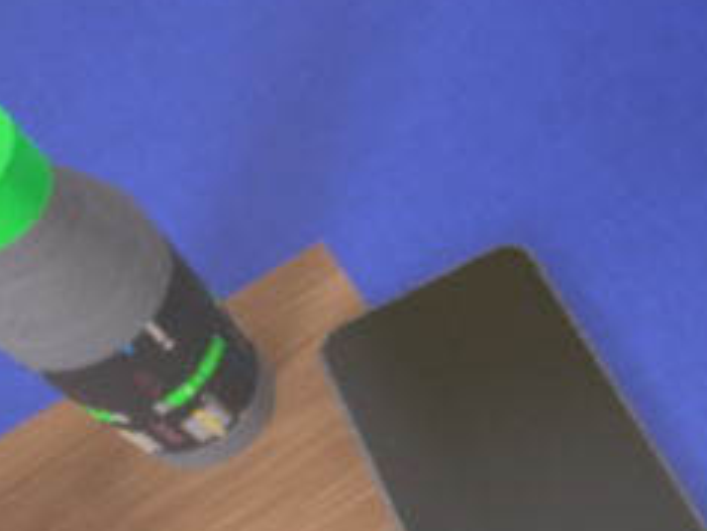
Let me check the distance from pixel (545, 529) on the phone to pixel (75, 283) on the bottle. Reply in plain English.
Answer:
In the real scene, pixel (545, 529) on the phone and pixel (75, 283) on the bottle are separated by 132 millimetres, point to point.
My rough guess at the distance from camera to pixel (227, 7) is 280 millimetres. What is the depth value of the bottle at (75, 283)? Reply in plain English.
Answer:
The bottle at (75, 283) sits 210 millimetres from the camera.
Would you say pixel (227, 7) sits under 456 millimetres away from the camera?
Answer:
Yes
